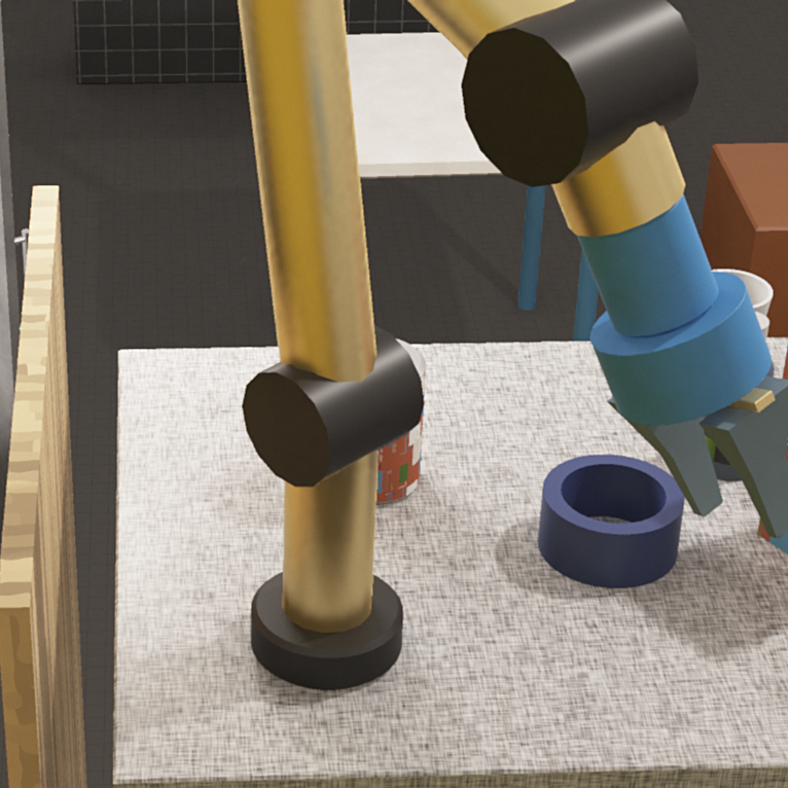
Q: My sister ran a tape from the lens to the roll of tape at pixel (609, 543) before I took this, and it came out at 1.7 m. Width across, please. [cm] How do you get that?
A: Distance from the camera = 170.0 cm, as given
Opposite edges: (540, 513), (680, 529)
Size in the image = sqrt((680 - 540)**2 + (529 - 513)**2) = 141 px
Focal length ~ 2180 px
Actual size = distance from the camera * size in the image / focal length = 170.0 * 141 / 2180 = 11.0 cm
